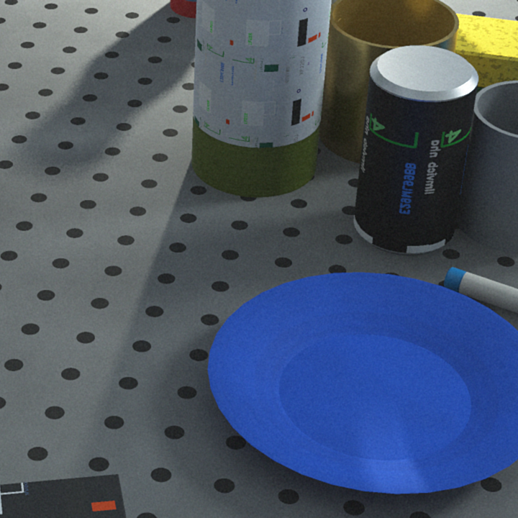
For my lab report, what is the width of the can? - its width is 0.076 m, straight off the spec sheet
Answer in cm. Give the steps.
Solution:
Real span = 7.6 cm, as given
No estimate is needed, so the answer is 7.6 cm.
